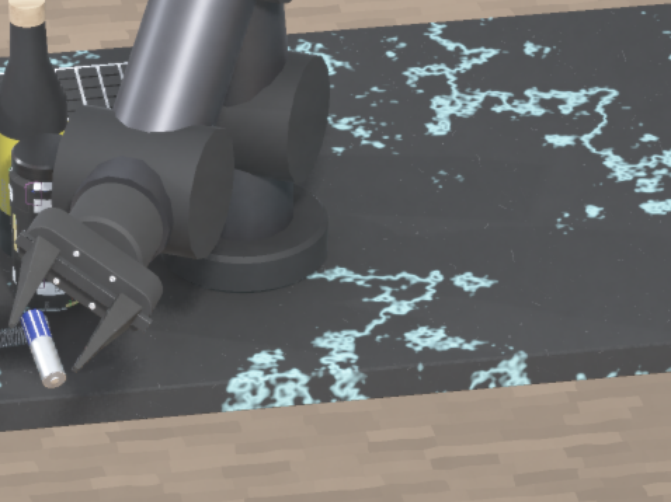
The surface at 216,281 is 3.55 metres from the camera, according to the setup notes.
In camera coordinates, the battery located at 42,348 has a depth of 3.26 metres.
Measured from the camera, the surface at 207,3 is 3.42 metres away.
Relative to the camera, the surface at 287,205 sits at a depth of 3.56 metres.
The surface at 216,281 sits 3.55 metres from the camera.
